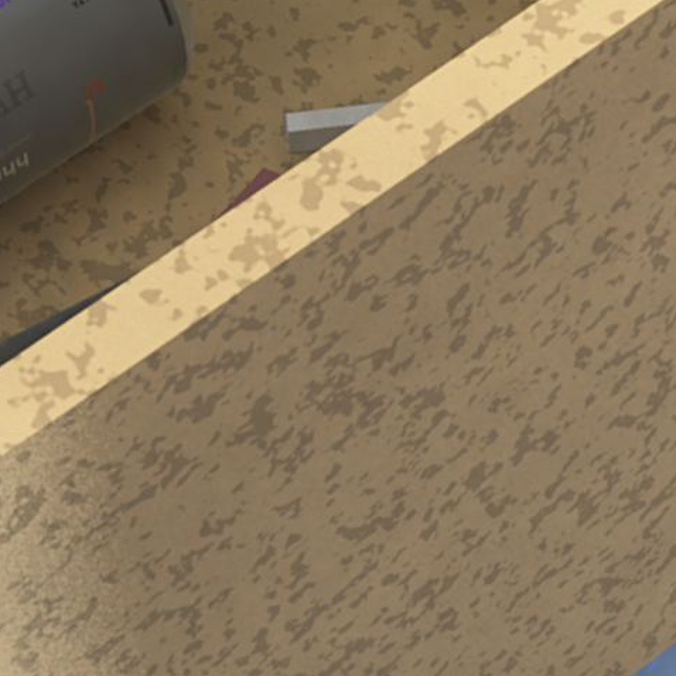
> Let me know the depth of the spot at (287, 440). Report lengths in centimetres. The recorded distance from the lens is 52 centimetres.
52 centimetres
